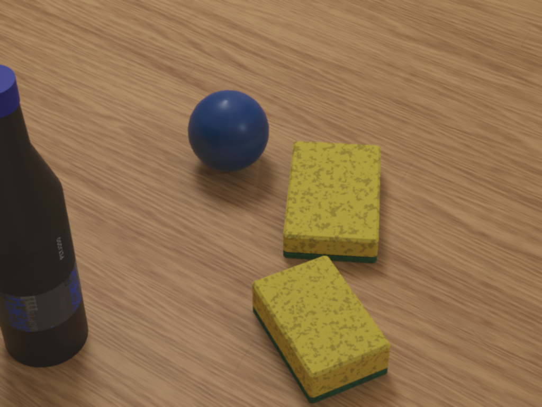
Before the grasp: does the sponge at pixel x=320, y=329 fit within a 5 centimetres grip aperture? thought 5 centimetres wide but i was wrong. nope
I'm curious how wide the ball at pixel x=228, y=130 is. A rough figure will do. The span of the ball at pixel x=228, y=130 from edge to edge is 6 centimetres.
